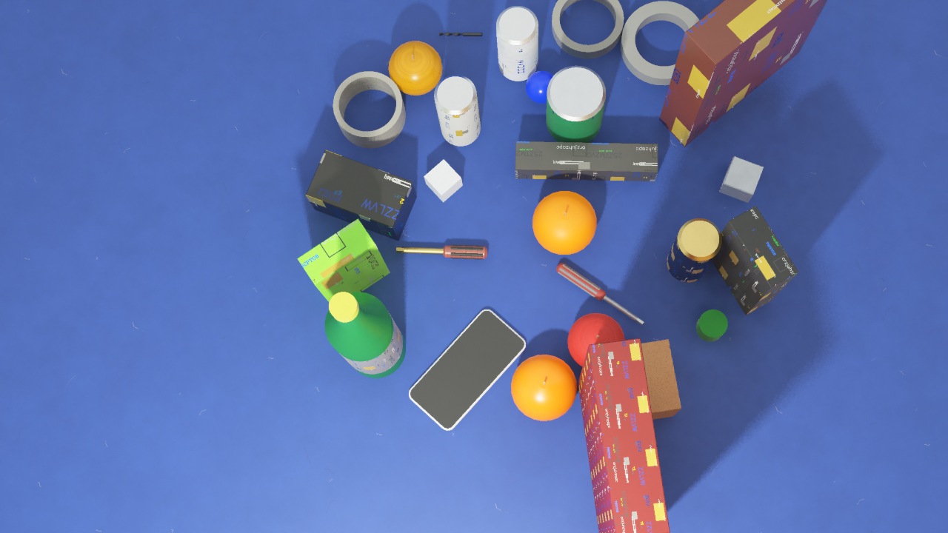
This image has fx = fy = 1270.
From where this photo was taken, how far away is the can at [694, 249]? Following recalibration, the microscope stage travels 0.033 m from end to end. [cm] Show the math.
Physical size ≈ 5.0 cm
Edge pixels: (675, 240), (712, 259)
Size in pixels = √((712 − 675)² + (259 − 240)²) = 42 px
Distance = focal length × physical size ÷ size in pixels = 1270 × 5.0 ÷ 42 = 151.2 cm
